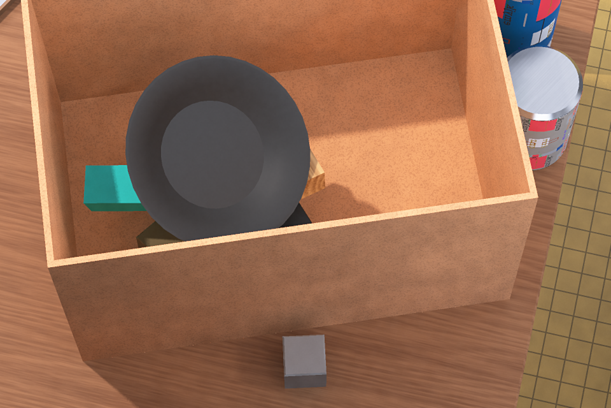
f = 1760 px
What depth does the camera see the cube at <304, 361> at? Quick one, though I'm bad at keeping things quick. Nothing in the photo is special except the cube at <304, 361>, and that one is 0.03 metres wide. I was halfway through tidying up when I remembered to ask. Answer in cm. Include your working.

True span = 3.0 cm, as given
Edges: (284, 362), (325, 360)
Apparent span = sqrt((325 - 284)^2 + (362 - 360)^2) = 41 px
Distance = focal length * true span / apparent span = 1760 * 3.0 / 41 = 128.8 cm
